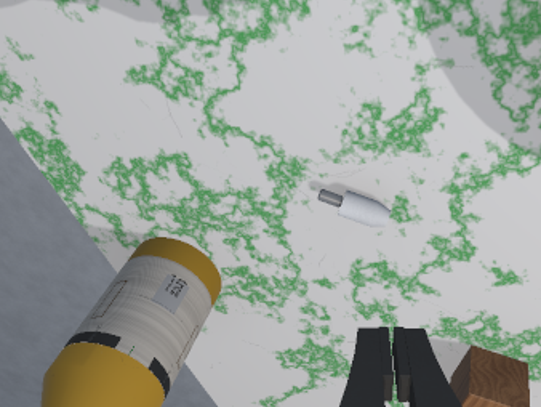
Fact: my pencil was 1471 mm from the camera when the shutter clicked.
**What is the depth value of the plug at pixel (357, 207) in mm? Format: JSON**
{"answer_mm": 250}

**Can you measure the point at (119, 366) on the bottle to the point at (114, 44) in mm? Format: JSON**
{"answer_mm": 136}

